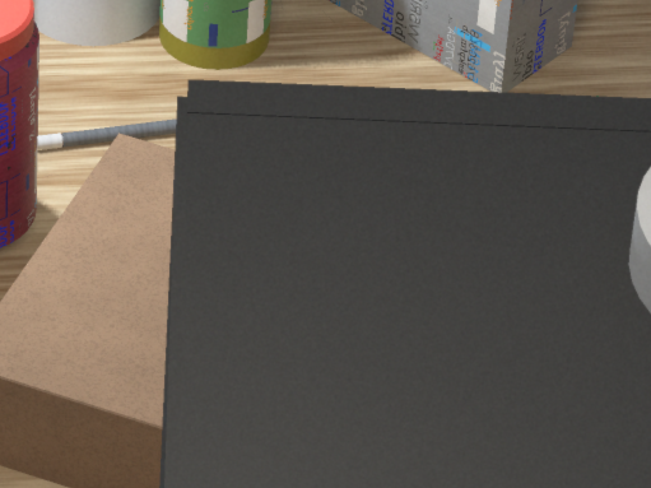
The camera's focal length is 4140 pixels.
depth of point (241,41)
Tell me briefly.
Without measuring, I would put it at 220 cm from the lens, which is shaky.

226 cm or so.

